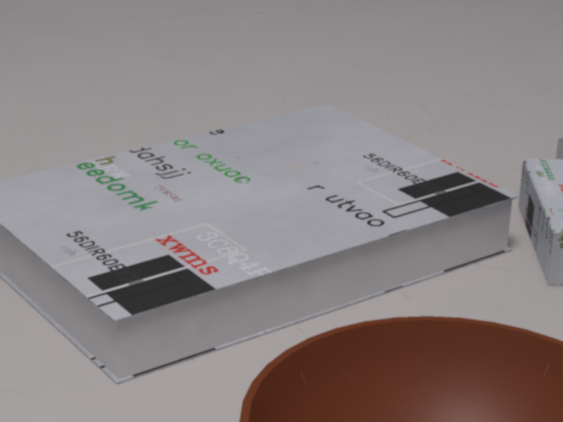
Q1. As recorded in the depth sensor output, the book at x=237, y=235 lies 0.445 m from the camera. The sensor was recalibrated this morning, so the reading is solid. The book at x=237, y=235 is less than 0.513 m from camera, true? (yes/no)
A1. yes

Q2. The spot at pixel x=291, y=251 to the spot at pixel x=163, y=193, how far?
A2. I get 0.063 m.

